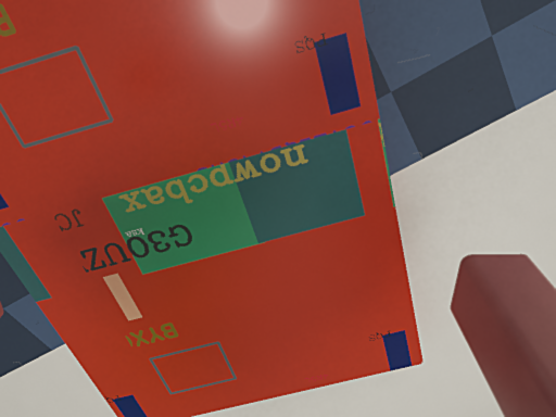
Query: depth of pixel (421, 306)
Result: 233 millimetres
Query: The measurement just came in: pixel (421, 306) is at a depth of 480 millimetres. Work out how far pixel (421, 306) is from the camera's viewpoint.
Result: 480 millimetres
